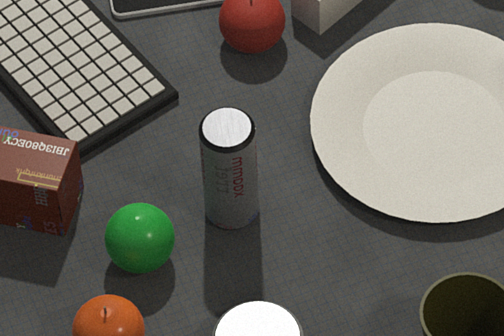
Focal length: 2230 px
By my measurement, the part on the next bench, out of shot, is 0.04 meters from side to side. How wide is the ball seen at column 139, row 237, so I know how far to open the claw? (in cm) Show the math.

Distance ≈ 210.2 cm
Endpoints: (104, 237), (174, 237)
Span in pixels = 174 - 104 = 70 px
True span = distance * span in pixels / focal length = 210.2 * 70 / 2230 = 6.6 cm
